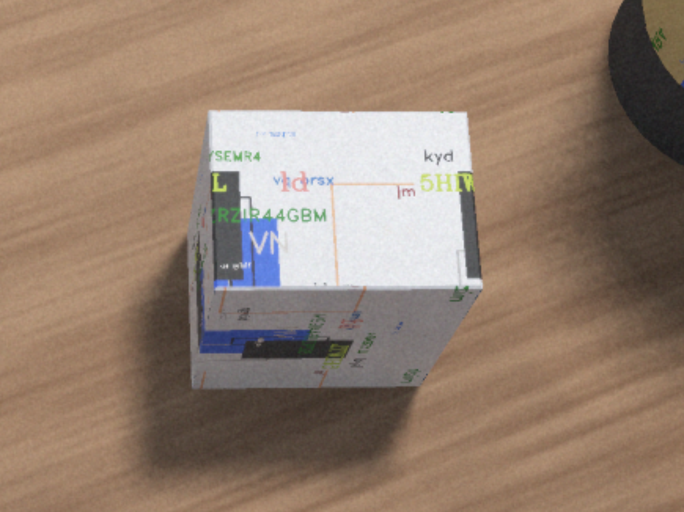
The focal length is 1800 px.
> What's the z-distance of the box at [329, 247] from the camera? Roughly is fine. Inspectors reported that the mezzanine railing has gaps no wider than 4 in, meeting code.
19 in
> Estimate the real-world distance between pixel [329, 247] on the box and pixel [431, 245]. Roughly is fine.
1 in
